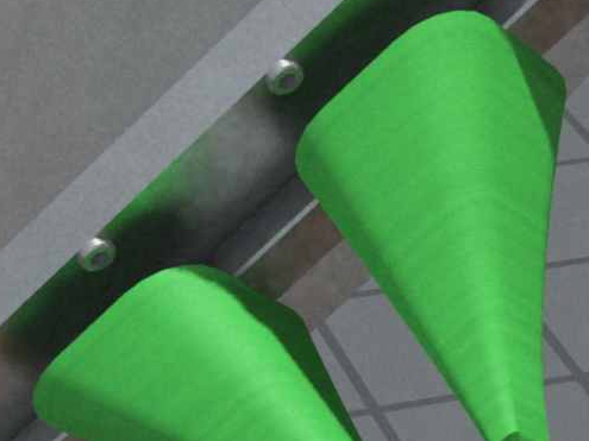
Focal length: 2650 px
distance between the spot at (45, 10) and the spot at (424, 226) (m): 0.062
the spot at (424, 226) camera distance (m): 0.326
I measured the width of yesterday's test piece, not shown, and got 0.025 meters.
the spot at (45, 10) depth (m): 0.352
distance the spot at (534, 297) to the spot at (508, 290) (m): 0.007
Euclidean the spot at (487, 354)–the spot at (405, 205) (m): 0.022
